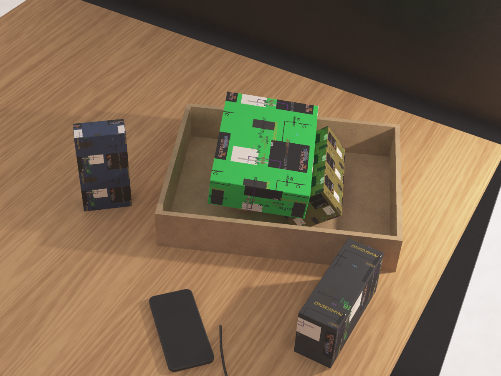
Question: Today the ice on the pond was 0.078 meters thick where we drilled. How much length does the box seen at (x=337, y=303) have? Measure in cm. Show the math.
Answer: Depth ~ 126.1 cm
Endpoints: (305, 356), (369, 246)
Apparent size = sqrt((369 - 305)**2 + (356 - 246)**2) = 127 px
Focal length ~ 830 px
Real size = depth * apparent size / focal length = 126.1 * 127 / 830 = 19.3 cm
